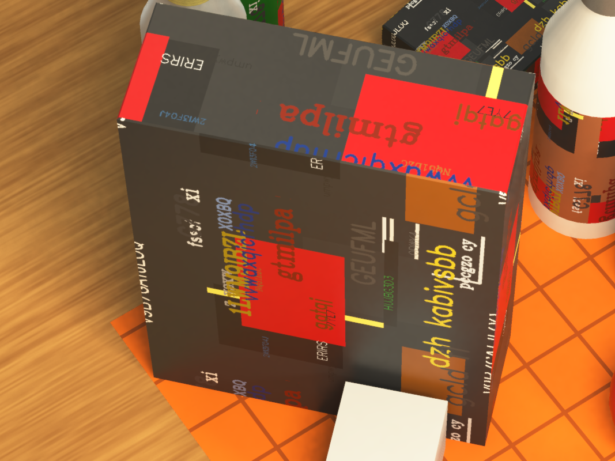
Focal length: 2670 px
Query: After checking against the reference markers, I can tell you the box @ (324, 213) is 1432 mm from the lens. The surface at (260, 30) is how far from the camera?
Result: roughly 1428 mm
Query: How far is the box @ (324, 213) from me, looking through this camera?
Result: 1432 mm
